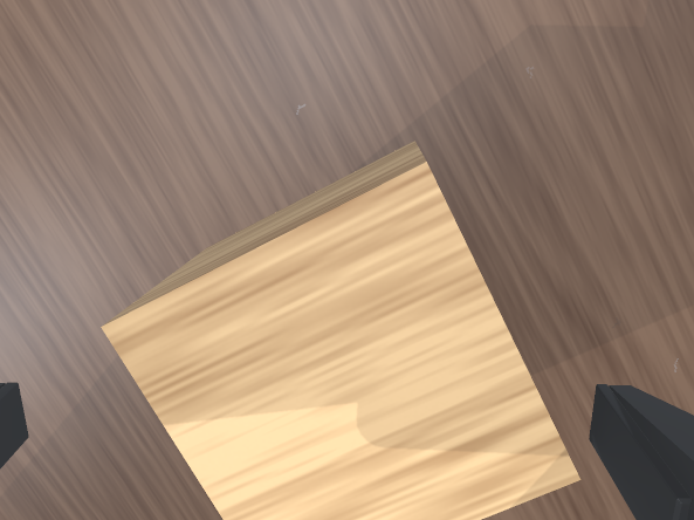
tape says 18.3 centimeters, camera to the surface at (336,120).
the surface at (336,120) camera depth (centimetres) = 18.3
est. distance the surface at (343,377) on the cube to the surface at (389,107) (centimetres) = 8.9
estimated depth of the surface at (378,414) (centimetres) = 12.5
